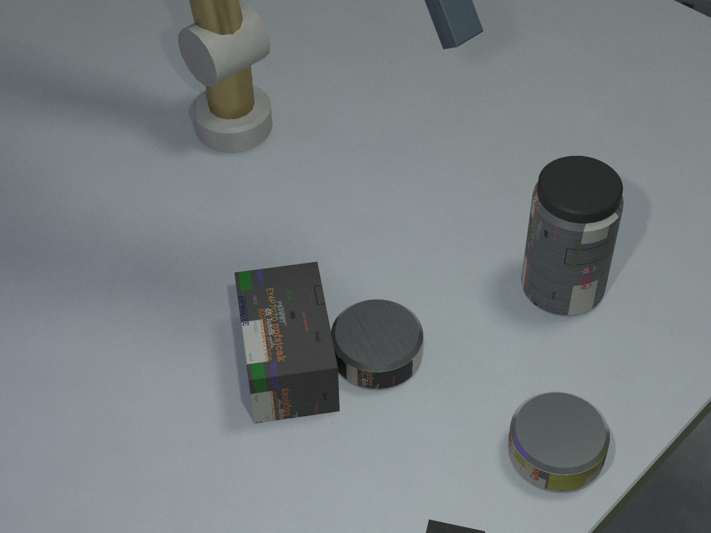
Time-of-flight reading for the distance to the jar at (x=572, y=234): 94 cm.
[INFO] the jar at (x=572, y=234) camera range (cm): 94
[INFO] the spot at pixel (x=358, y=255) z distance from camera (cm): 107
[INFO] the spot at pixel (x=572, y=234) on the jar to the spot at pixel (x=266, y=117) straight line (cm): 35
